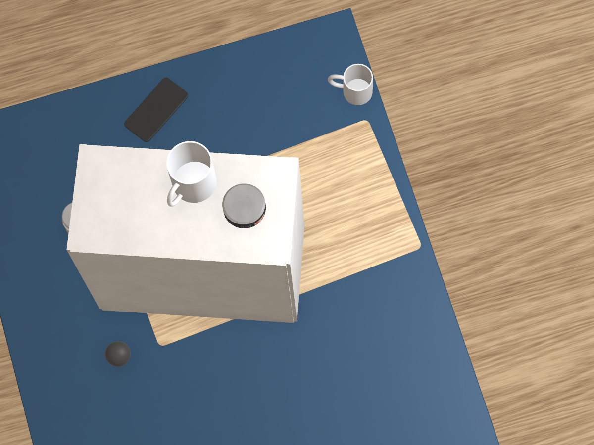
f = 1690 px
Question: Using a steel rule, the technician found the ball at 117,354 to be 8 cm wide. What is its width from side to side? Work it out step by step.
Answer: True span = 8.0 cm (from the question)
So the width is 8.0 cm.
